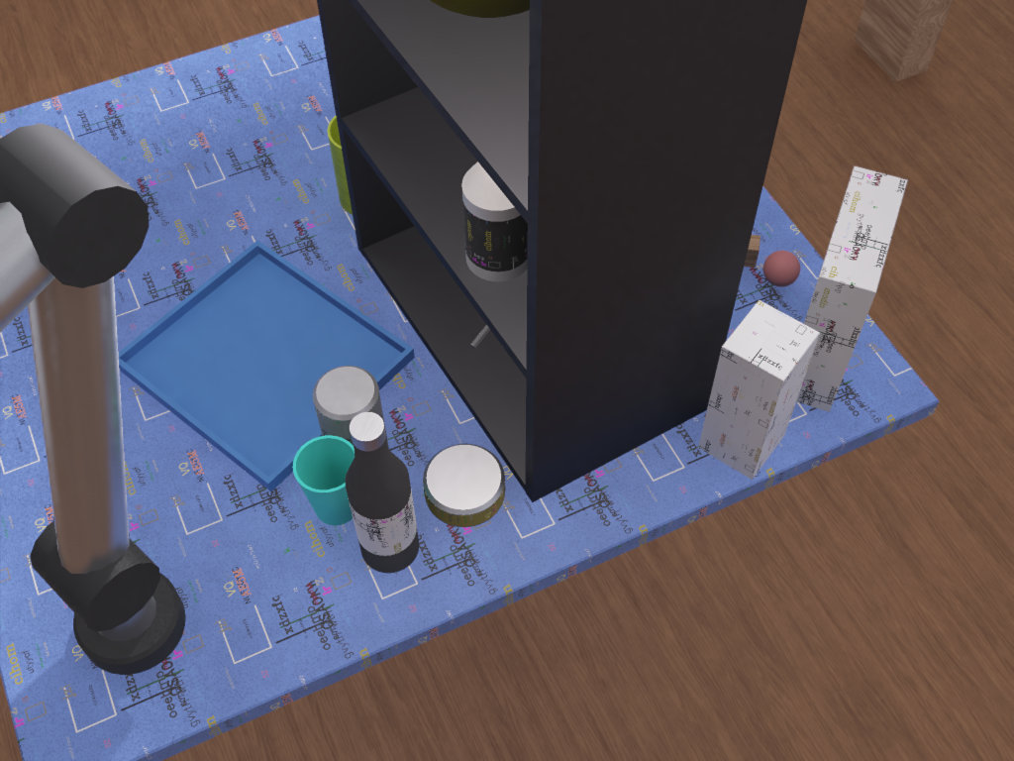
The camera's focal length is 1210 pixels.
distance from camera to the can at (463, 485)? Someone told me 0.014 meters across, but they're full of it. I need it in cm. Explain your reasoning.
Physical size ≈ 8.3 cm
Edges: (423, 485), (504, 485)
Size in pixels = 504 - 423 = 81 px
Depth = focal length * physical size / size in pixels = 1210 * 8.3 / 81 = 124.0 cm
